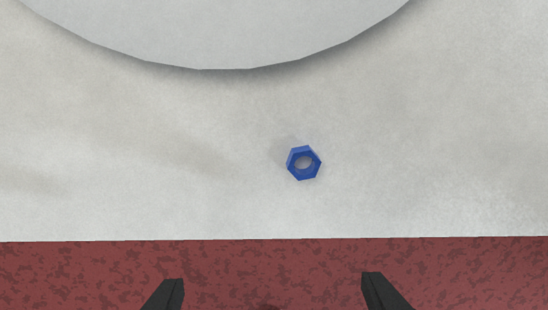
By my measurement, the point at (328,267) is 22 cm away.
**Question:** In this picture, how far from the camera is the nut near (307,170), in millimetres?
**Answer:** 191

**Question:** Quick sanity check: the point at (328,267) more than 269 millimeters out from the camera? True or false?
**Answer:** False.

